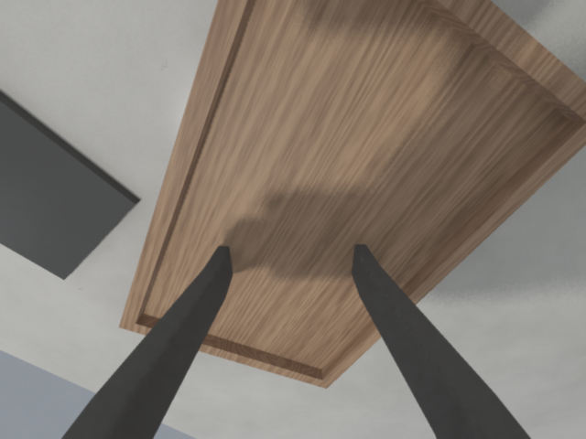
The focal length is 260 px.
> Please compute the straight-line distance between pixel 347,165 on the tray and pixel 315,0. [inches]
approximately 2.3 inches
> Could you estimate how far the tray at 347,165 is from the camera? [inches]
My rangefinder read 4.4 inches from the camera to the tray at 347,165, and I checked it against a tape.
4.4 inches
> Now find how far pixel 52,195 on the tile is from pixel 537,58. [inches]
approximately 7.8 inches
